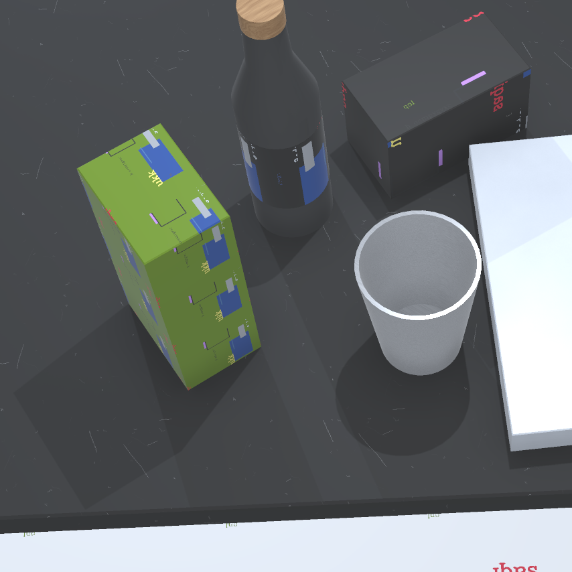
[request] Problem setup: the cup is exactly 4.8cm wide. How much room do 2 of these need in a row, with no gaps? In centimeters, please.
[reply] 9.6cm
